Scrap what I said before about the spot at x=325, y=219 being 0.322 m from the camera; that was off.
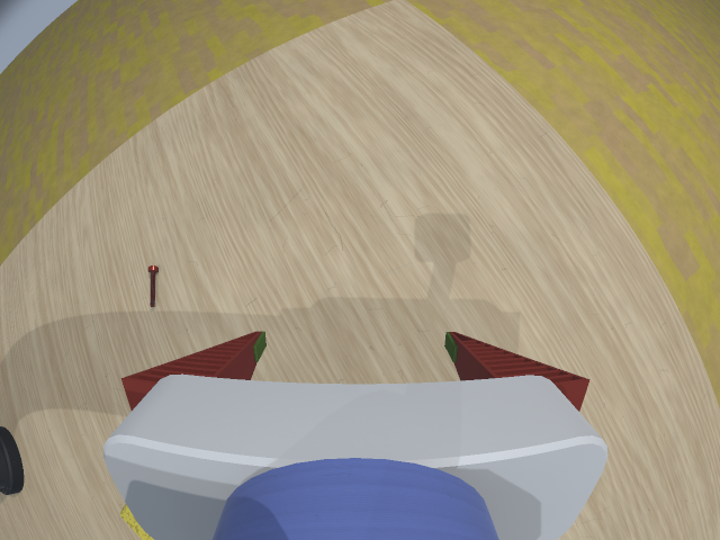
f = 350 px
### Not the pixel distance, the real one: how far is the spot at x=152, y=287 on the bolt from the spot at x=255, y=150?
0.151 m.

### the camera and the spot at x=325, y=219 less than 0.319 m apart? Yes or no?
Yes.

